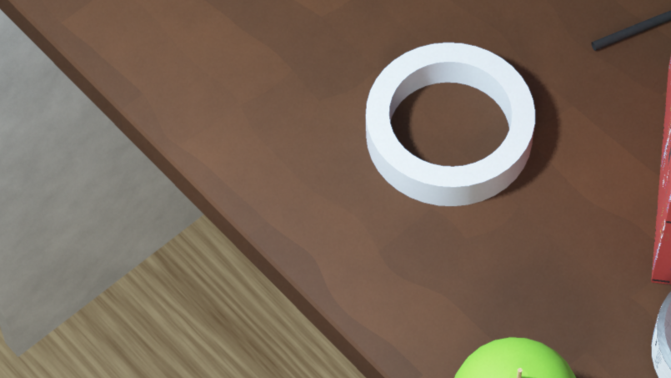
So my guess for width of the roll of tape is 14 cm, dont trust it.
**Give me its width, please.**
around 10 cm

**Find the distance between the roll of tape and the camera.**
around 139 cm

